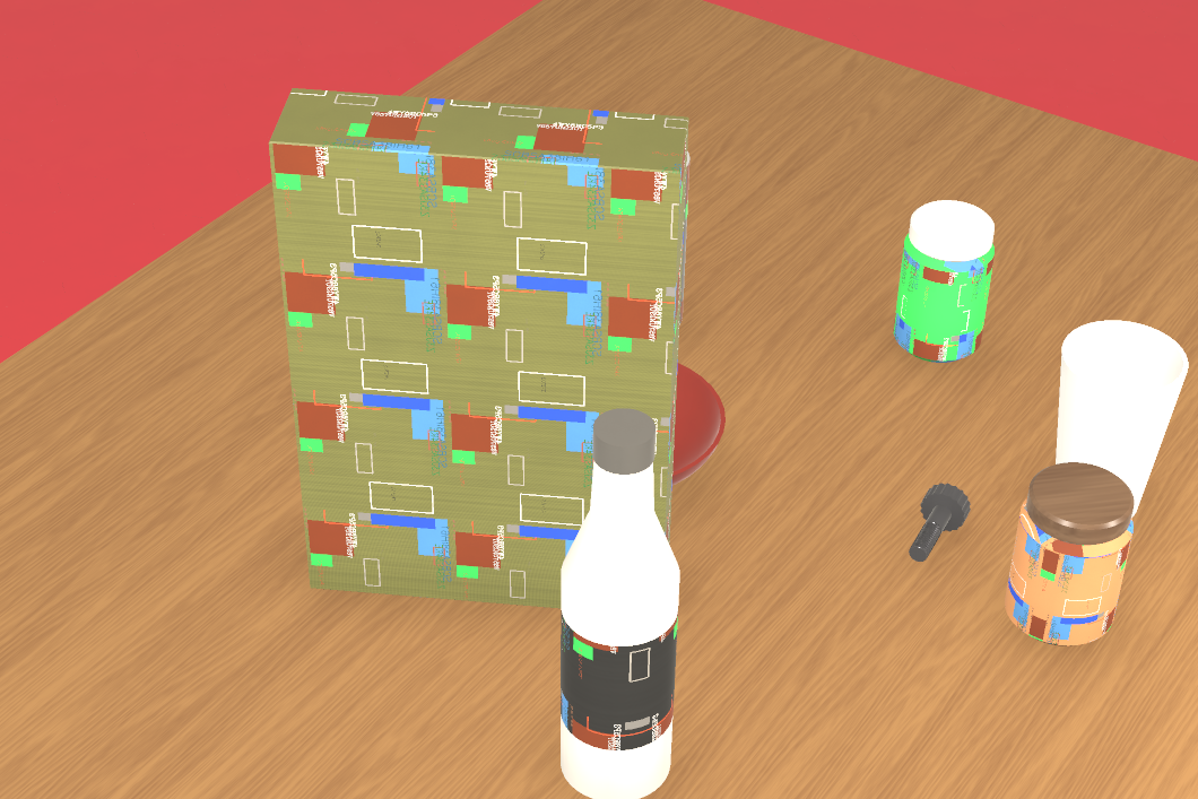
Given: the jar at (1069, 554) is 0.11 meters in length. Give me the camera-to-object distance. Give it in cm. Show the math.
True size = 11.0 cm, as given
Opposite edges: (1052, 643), (1088, 463)
Size in the image = √((1088 - 1052)² + (643 - 463)²) = 184 px
Focal length ≈ 2240 px
Depth = focal length × true size / size in the image = 2240 × 11.0 / 184 = 133.9 cm
